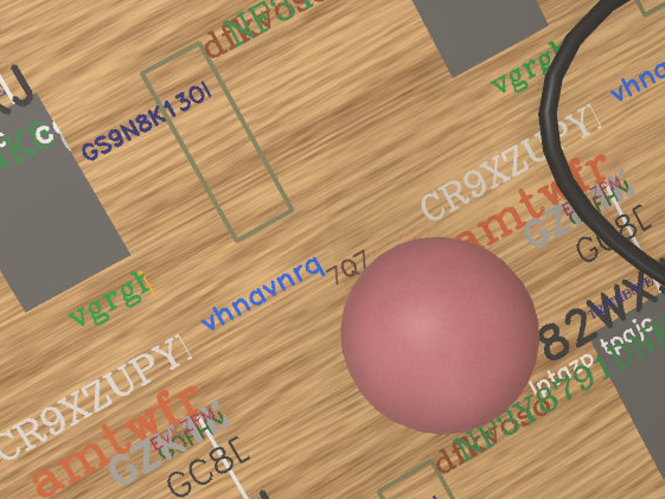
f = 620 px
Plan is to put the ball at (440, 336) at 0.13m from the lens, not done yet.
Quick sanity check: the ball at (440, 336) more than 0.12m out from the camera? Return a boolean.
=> true
